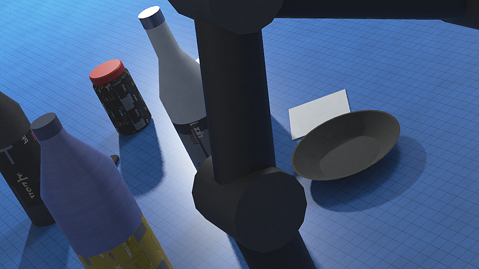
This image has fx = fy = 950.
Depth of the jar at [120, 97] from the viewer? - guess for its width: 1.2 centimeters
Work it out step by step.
Physical size ≈ 6.5 cm
Opposite edges: (103, 106), (137, 88)
Size in pixels = √((137 − 103)² + (106 − 88)²) = 38 px
Depth = focal length × physical size / size in pixels = 950 × 6.5 / 38 = 162.5 cm
